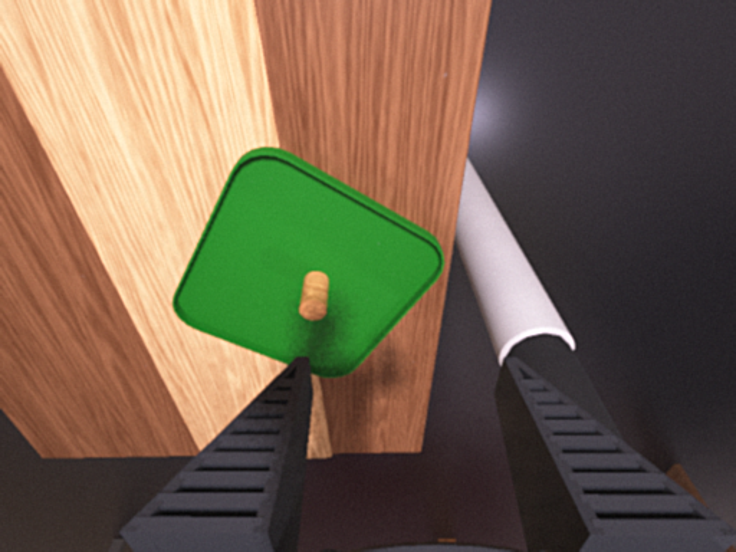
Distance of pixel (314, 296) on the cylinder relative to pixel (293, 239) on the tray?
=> About 0.062 metres.
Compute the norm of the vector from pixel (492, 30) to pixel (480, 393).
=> About 1.556 metres.
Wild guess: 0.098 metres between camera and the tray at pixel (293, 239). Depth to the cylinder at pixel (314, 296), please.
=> About 0.413 metres.
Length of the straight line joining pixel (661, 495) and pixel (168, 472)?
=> About 2.842 metres.
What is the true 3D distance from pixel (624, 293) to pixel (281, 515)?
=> About 1.916 metres.
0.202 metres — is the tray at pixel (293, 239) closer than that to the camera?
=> Nope.
